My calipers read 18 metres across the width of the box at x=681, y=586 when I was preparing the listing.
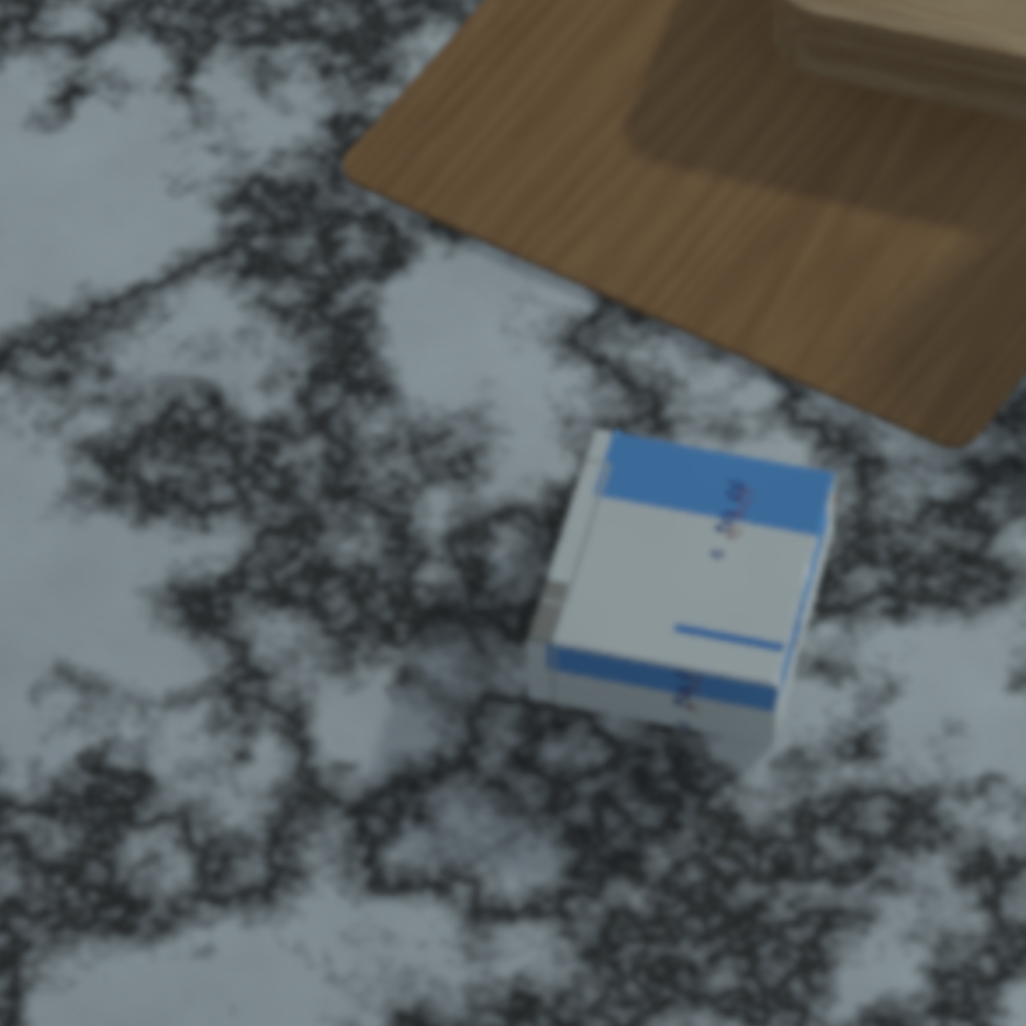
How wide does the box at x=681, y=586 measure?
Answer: About 0.08 metres, going by the photo. Is 18 metres a typo?
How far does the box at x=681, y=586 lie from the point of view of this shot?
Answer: 1.7 metres
